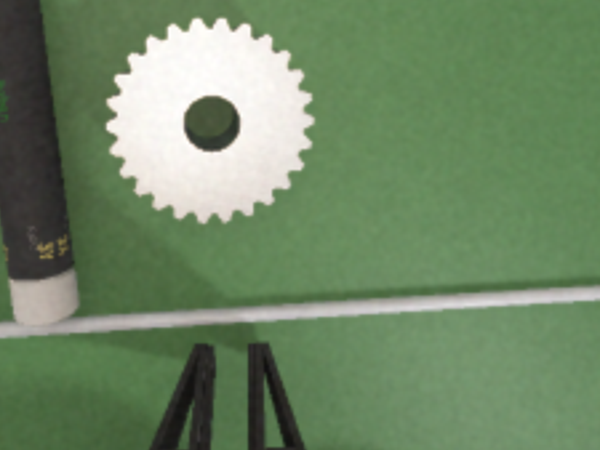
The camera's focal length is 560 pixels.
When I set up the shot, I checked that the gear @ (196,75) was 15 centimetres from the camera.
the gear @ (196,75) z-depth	15 centimetres.
